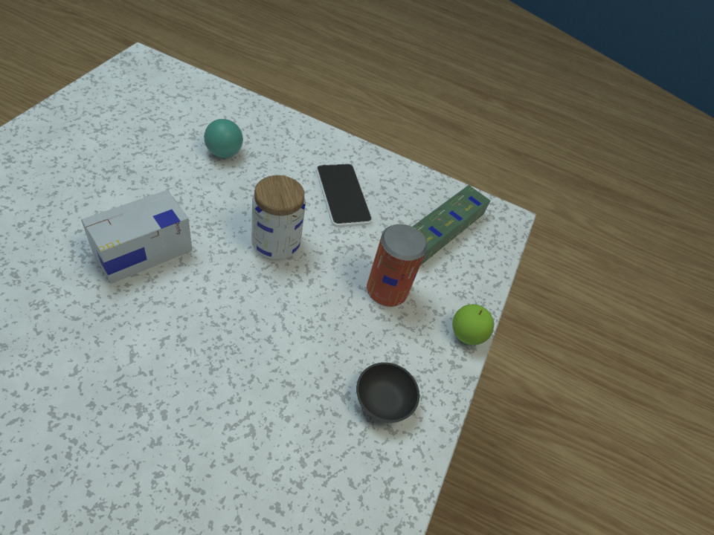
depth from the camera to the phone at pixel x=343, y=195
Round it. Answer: 37 inches
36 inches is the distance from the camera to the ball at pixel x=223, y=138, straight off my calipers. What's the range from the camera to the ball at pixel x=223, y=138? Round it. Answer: 36 inches
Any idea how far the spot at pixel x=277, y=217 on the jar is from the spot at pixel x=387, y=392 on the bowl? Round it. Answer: 11 inches
